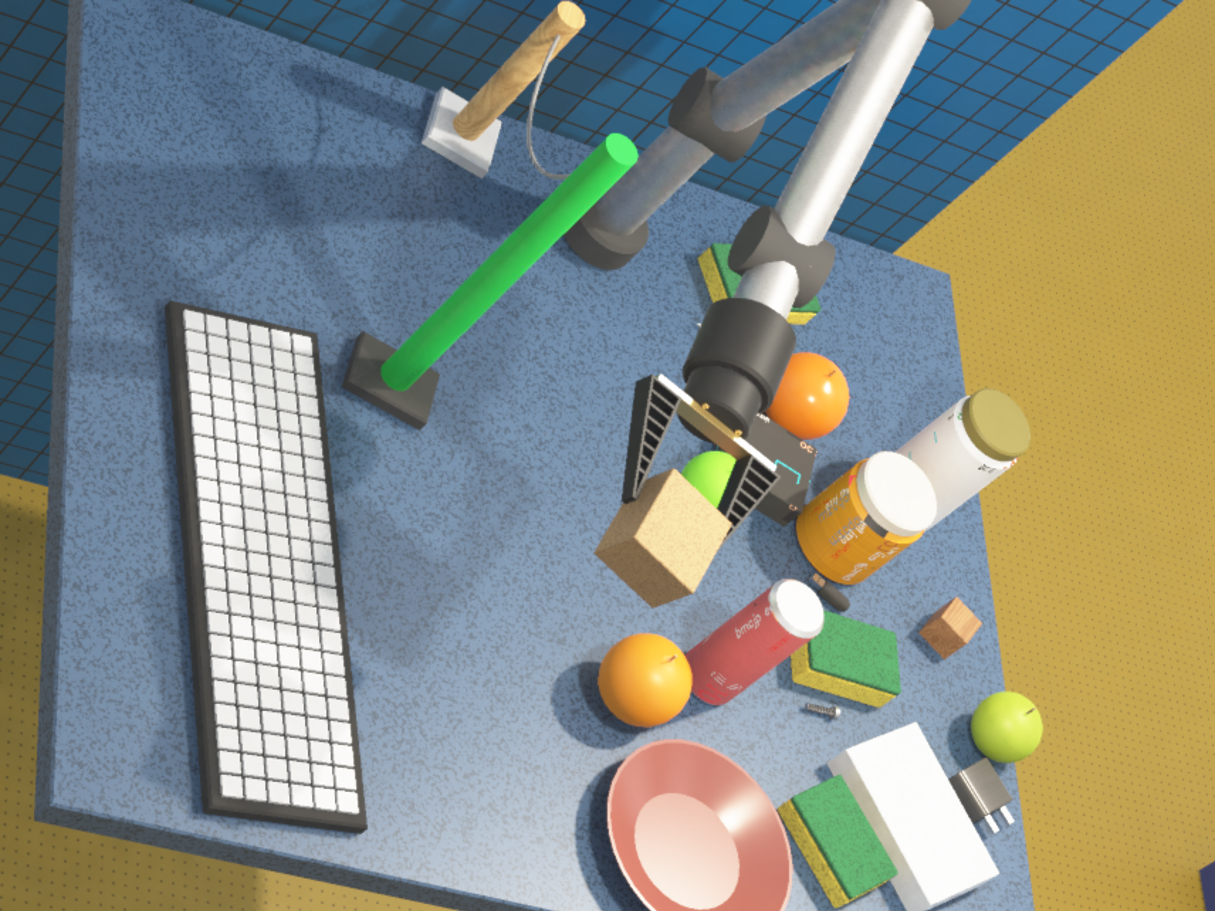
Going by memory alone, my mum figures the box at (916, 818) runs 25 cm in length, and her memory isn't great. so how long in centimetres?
15 cm
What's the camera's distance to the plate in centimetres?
260 cm
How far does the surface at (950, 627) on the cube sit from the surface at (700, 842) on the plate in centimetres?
37 cm
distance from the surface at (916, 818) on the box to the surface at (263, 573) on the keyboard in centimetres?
61 cm
